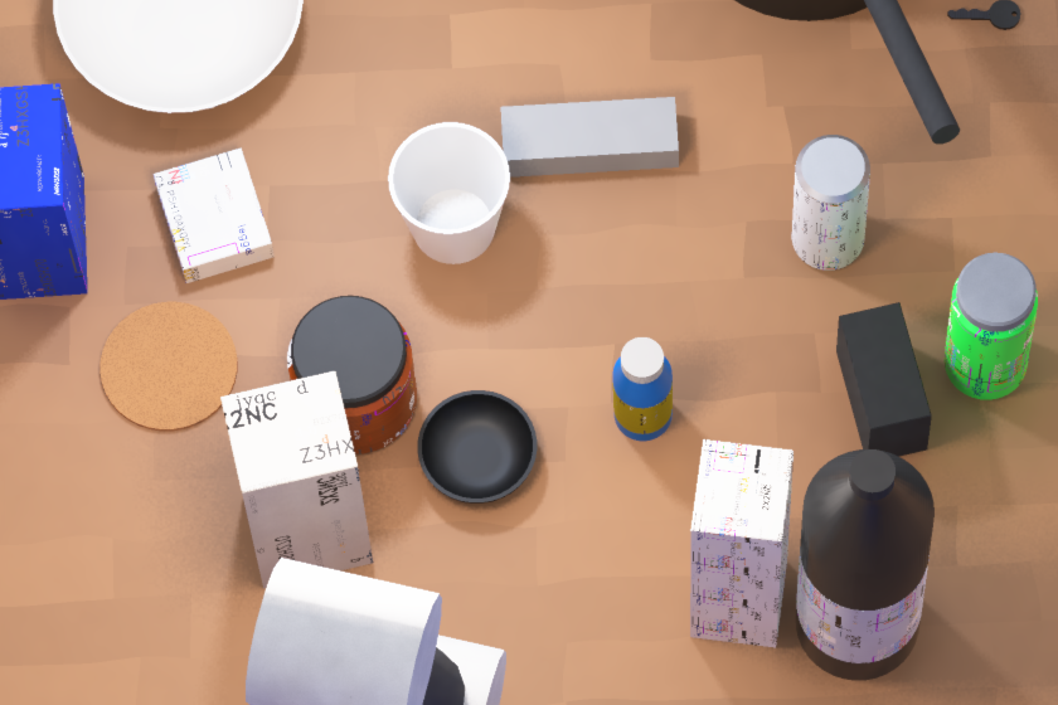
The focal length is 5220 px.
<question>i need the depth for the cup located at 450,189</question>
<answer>3.81m.</answer>
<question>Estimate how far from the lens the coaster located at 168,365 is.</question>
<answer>3.76m.</answer>
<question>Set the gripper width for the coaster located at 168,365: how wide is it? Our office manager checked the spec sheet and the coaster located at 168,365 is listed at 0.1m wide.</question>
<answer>0.1m.</answer>
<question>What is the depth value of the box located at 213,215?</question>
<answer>3.86m.</answer>
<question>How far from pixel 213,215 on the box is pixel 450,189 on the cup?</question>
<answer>0.18m.</answer>
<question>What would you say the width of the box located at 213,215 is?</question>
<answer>0.07m.</answer>
